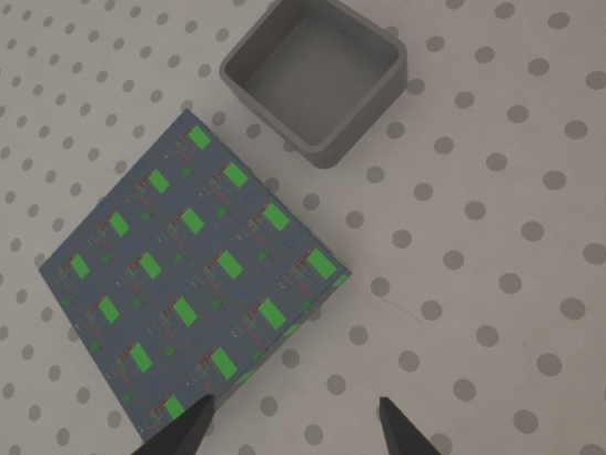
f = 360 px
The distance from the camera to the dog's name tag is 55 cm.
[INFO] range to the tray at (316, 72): 31.6 cm
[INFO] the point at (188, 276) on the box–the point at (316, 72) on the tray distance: 20.3 cm
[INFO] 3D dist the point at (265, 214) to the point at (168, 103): 17.6 cm
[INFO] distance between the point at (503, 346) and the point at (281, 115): 24.9 cm
